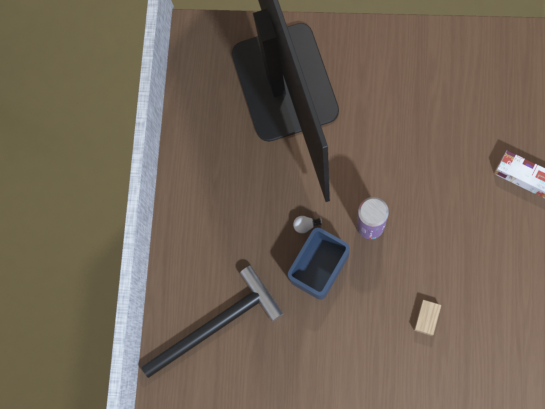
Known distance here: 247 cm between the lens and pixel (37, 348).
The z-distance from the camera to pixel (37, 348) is 247 cm.
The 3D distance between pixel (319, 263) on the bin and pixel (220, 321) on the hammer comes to 22 cm.
